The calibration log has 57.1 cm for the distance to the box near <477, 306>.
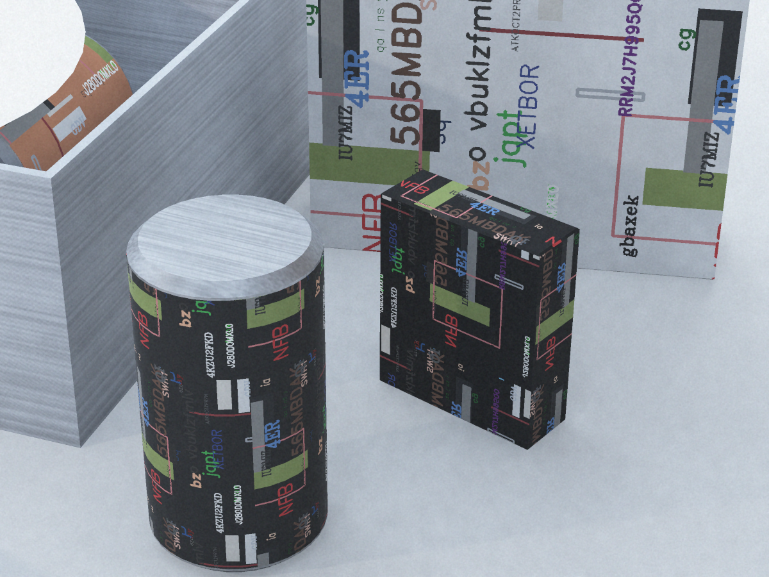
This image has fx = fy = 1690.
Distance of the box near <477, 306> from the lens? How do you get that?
Depth = 57.1 cm (your figure)
Answer: 57.1 cm
